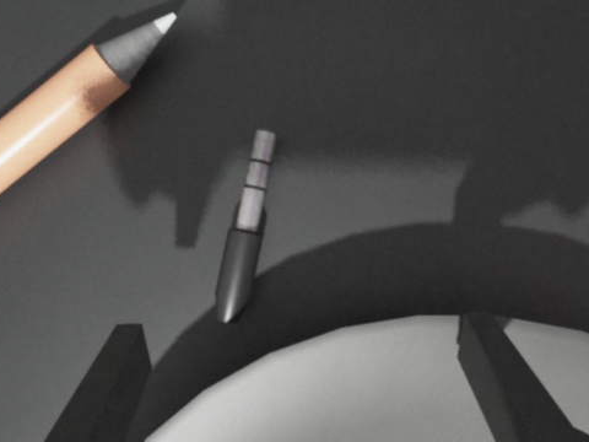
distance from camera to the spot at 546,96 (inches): 5.1
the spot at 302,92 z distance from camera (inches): 5.3
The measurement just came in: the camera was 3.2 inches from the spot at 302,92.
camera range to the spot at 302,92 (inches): 3.2
